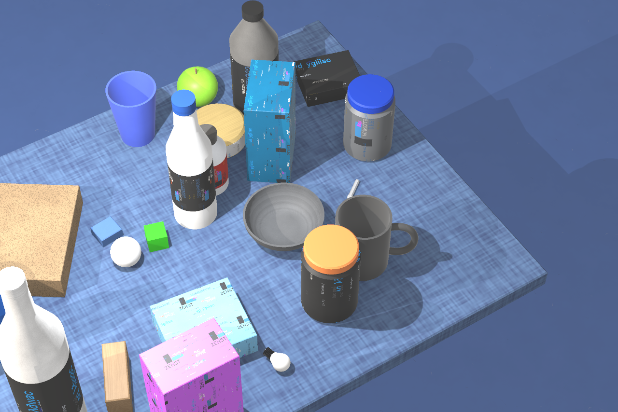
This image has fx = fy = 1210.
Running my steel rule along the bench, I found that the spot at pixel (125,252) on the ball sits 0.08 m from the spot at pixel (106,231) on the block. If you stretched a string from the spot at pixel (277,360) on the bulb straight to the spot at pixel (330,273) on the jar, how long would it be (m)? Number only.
0.17

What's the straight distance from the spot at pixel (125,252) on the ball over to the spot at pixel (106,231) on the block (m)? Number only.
0.08

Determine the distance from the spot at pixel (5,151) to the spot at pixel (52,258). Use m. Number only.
1.31

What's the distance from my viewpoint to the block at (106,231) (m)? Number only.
2.07

